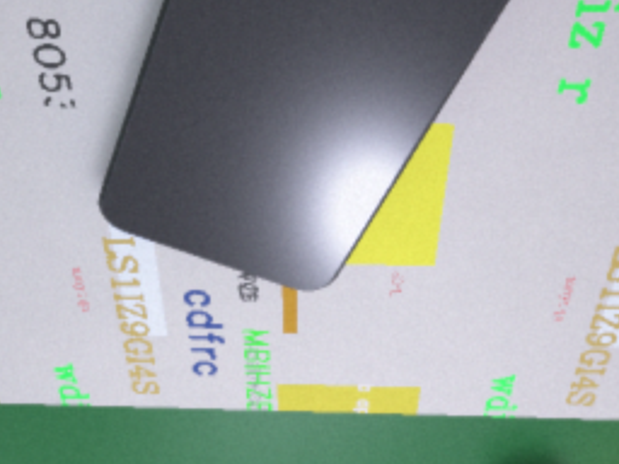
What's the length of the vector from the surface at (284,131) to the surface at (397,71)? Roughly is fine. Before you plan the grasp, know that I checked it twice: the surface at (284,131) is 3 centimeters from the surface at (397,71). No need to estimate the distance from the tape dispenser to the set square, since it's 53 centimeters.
3 centimeters.
